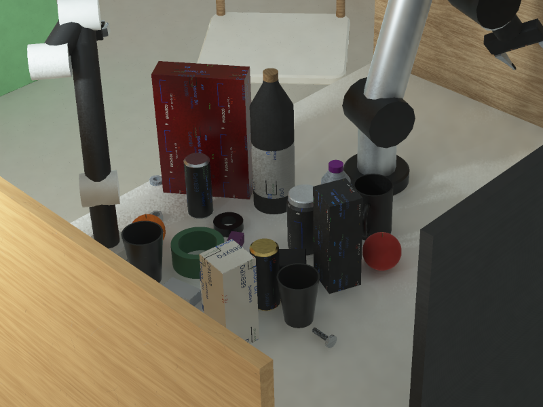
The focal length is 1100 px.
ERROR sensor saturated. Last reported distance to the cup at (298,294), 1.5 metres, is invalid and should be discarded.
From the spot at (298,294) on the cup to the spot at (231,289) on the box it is 0.14 metres.
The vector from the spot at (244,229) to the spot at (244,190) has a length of 0.11 metres.
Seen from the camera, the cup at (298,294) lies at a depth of 1.93 metres.
